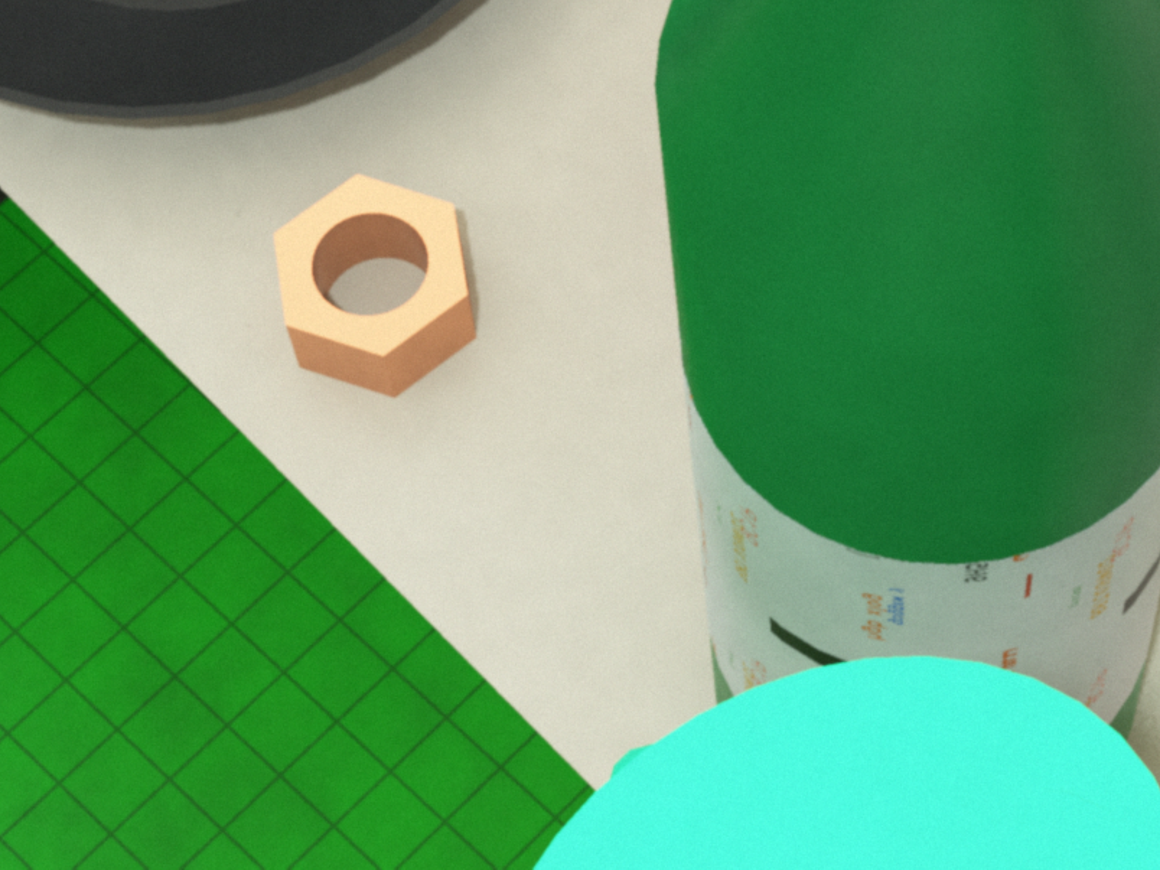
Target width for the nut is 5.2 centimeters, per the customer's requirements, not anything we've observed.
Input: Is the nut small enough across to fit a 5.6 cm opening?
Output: Yes.
